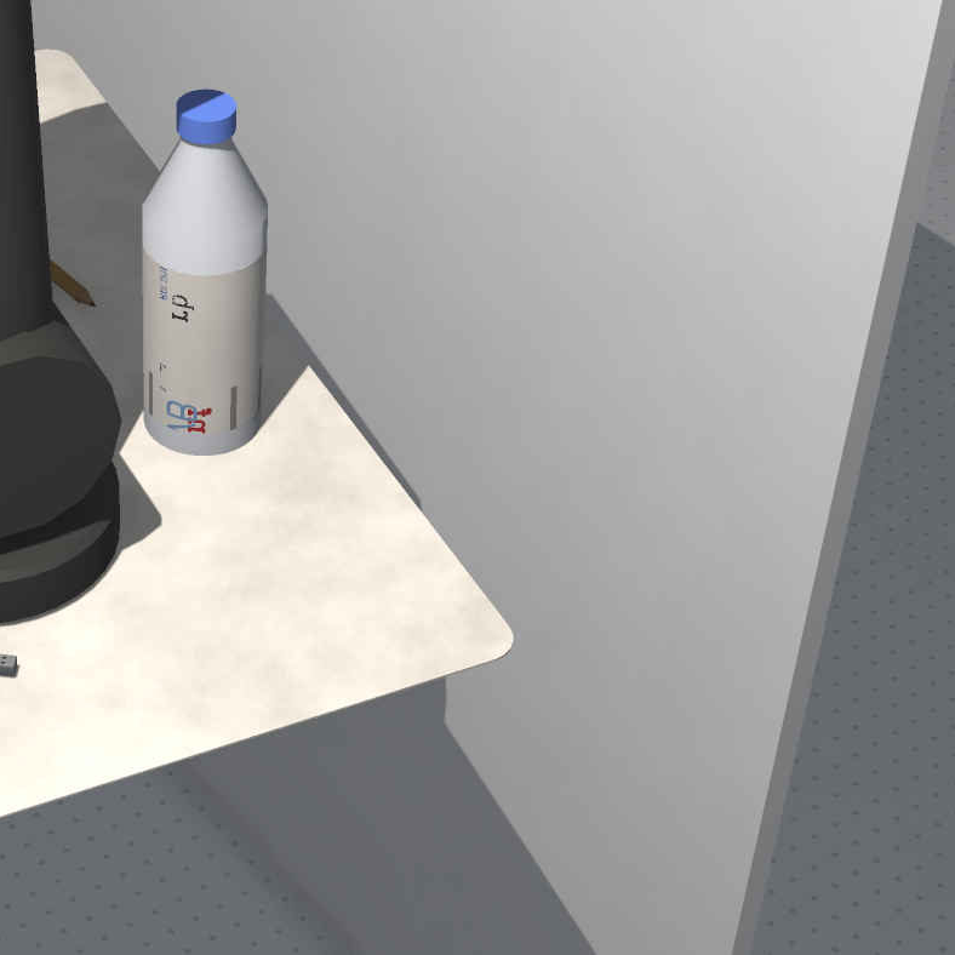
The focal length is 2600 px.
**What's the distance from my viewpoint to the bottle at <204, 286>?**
~1.32 metres

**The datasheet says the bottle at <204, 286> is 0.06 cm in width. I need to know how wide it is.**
I think there's been a mix-up: it looks like 0.06 metres, not 0.06 cm.

